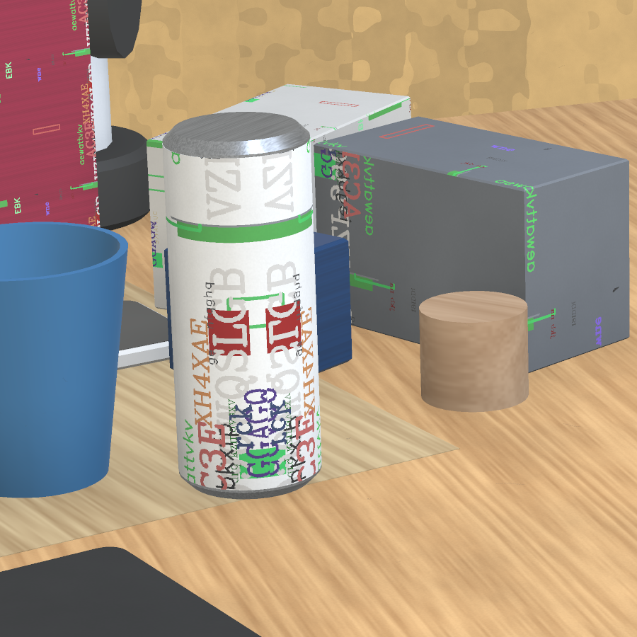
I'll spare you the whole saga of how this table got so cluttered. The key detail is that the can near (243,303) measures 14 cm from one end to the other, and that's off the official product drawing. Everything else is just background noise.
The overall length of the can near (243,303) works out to 14 cm.
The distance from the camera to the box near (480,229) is 123 cm.
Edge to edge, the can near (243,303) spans 5 cm.
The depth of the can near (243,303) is 108 cm.
